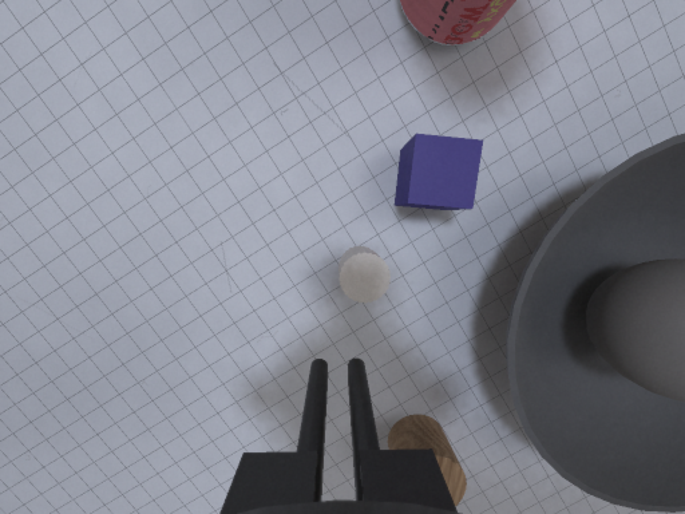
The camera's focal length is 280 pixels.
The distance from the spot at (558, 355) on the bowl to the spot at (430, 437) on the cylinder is 8.3 cm.
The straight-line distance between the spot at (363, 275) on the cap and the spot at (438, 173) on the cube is 5.2 cm.
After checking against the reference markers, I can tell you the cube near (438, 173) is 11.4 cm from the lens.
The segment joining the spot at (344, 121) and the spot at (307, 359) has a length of 12.6 cm.
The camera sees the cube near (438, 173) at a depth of 11.4 cm.
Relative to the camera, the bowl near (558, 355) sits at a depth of 15.2 cm.
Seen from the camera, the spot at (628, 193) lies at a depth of 12.8 cm.
